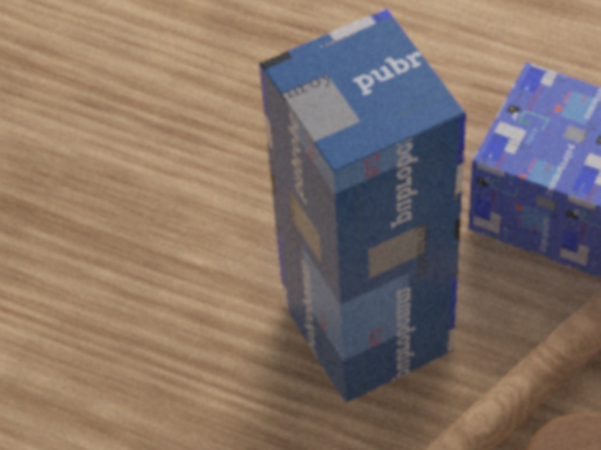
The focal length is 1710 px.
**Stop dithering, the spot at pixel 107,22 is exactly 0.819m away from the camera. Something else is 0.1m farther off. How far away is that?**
That comes to 0.919m.

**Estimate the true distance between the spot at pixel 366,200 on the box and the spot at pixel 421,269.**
Straight line: 0.063m.

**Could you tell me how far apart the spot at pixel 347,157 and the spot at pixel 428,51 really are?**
0.242m

